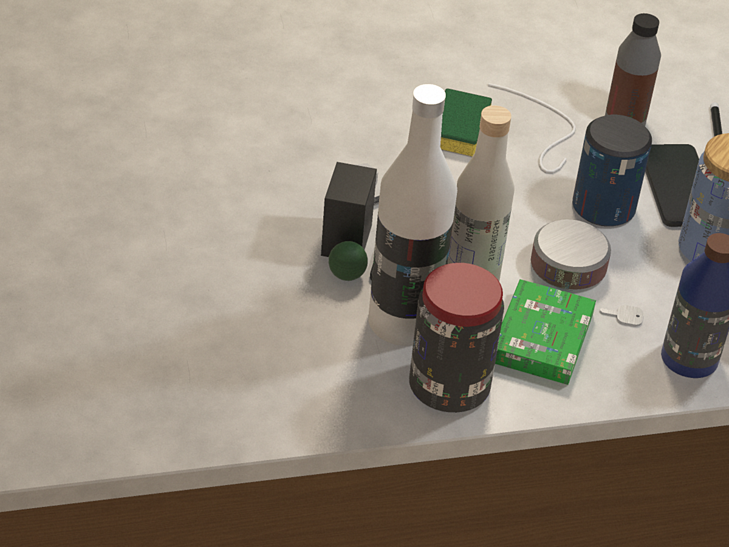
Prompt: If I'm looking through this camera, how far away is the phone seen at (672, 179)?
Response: Around 2 metres.

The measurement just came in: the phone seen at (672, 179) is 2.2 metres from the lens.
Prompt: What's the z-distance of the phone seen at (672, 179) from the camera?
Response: 2.2 metres.

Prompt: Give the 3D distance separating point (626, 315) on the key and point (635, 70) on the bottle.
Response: Around 0.4 metres.

